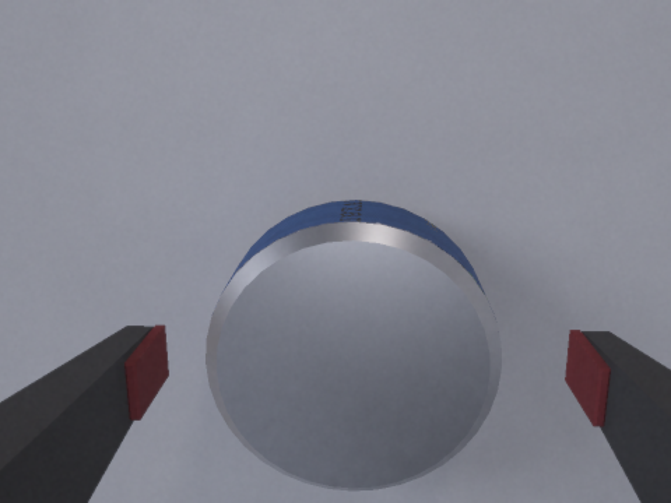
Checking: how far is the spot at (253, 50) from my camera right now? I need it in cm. about 19.8 cm
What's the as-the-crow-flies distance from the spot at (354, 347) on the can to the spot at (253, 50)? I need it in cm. about 9.1 cm
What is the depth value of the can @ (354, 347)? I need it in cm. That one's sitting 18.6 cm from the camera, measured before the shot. 18.6 cm
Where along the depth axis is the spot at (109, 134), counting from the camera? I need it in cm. about 20.7 cm
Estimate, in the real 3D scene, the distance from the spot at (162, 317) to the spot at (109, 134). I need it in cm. about 6.1 cm
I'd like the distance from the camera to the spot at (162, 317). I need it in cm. about 22.5 cm
